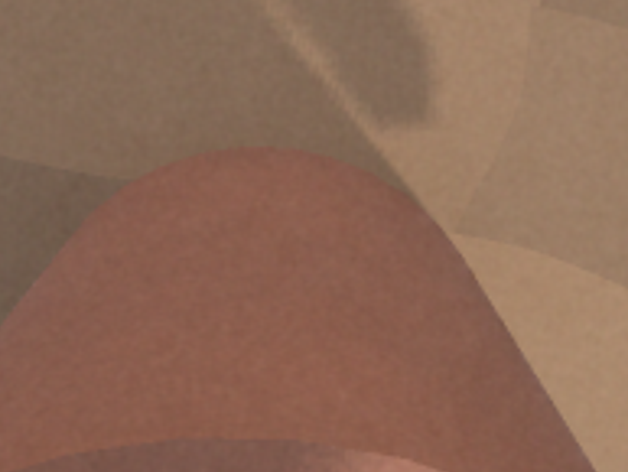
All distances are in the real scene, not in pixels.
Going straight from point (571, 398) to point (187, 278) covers 10 cm.
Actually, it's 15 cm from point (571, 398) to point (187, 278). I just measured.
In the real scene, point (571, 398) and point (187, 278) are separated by 15 cm, point to point.
